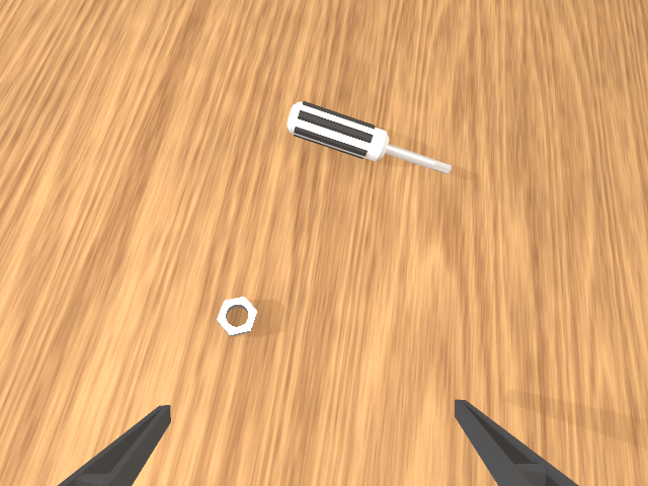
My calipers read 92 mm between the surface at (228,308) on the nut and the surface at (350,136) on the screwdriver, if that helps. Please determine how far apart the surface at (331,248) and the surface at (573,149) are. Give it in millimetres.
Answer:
154 mm
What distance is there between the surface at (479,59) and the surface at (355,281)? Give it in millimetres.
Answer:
158 mm
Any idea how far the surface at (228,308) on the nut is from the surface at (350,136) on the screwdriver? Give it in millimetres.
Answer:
92 mm
